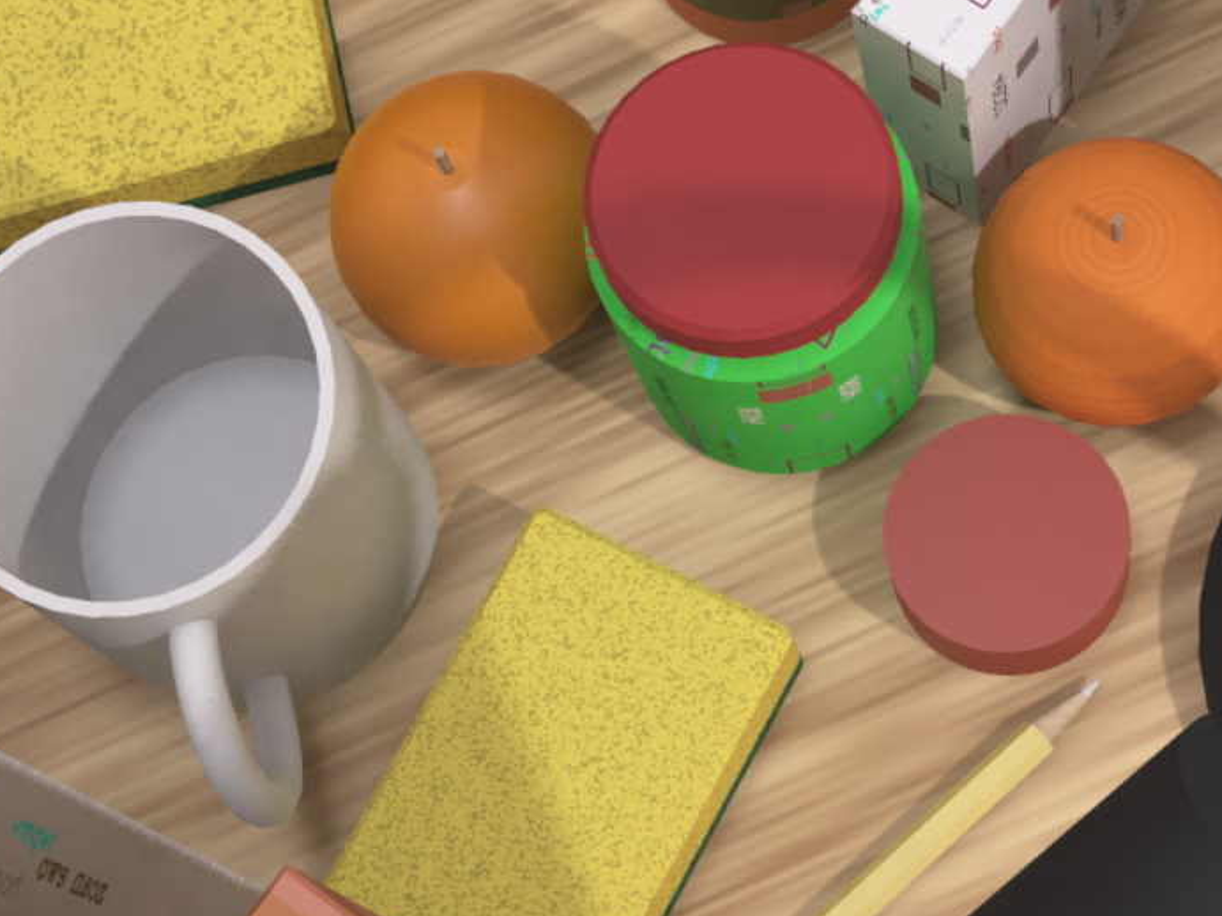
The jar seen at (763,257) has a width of 2.6 inches.
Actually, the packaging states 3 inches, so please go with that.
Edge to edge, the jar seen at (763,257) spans 3 inches.
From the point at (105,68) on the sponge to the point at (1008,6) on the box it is 9.9 inches.
